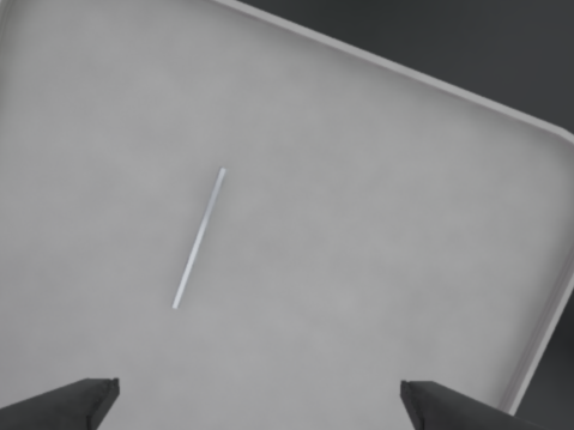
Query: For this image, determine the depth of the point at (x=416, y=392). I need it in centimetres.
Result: Around 11 cm
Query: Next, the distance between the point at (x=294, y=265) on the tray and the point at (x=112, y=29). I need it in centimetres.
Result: Around 13 cm
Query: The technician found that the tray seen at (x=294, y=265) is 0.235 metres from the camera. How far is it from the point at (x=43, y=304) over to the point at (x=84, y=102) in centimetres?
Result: Around 9.3 cm
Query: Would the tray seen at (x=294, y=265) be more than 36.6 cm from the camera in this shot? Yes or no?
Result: No
